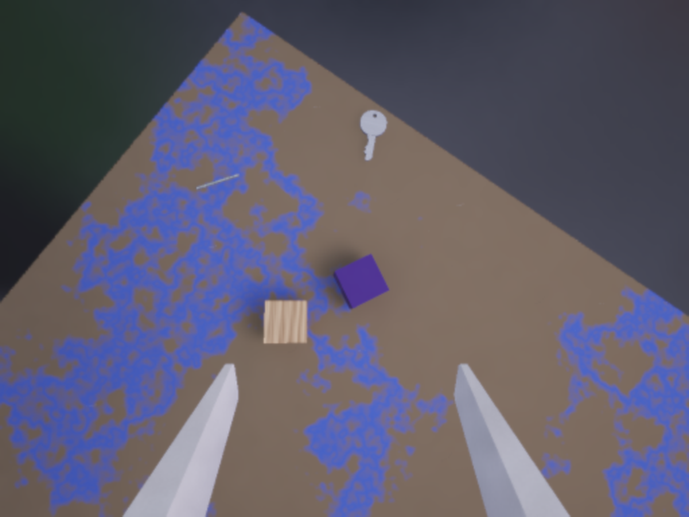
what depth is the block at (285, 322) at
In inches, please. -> About 13.1 inches
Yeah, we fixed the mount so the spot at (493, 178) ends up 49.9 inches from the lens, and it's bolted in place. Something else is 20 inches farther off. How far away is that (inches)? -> 69.9 inches
